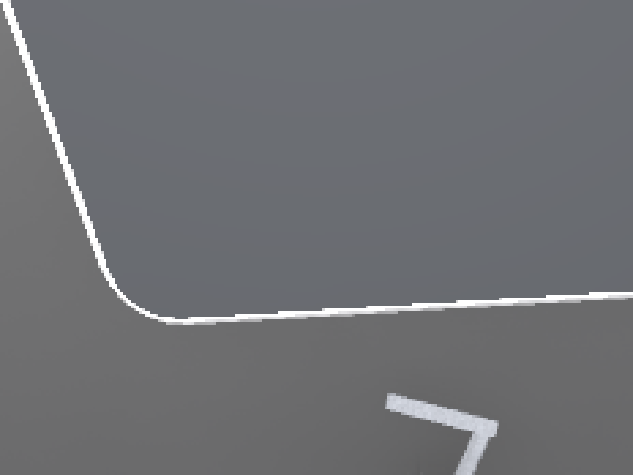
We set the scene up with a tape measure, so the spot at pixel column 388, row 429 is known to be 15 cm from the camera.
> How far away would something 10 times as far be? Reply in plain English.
That comes to 150 cm.
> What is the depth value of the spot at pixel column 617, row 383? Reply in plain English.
That's 13.6 cm.
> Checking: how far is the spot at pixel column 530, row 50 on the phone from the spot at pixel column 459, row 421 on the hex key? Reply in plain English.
7.4 cm
